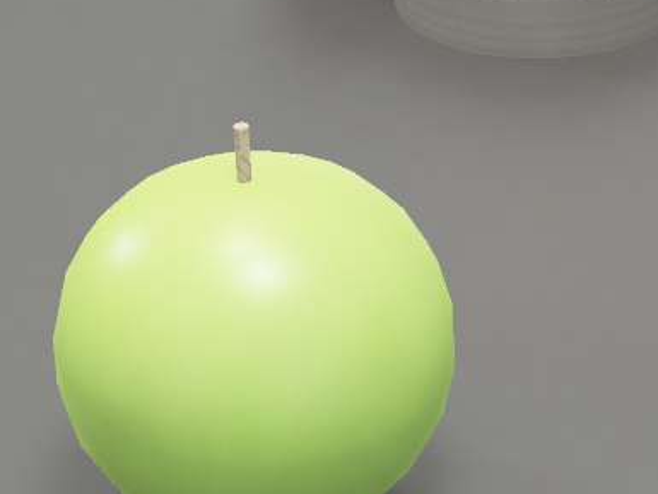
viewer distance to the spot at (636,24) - 78.9 centimeters
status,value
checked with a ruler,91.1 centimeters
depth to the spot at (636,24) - 91.1 centimeters
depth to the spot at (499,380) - 77.1 centimeters
